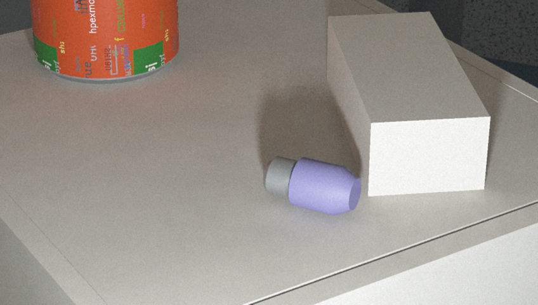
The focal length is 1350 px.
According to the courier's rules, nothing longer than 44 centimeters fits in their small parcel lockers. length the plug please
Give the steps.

Depth: about 55.7 cm
Endpoints: (264, 173), (360, 195)
Apparent size = sqrt((360 - 264)^2 + (195 - 173)^2) = 98 px
Real size = depth * apparent size / focal length = 55.7 * 98 / 1350 = 4.0 cm
